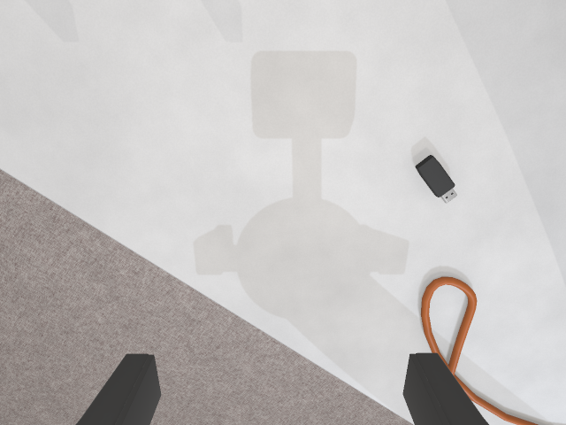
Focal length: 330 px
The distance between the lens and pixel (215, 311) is 121.8 cm.
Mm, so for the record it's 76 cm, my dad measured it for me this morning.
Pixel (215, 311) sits 76 cm from the camera.
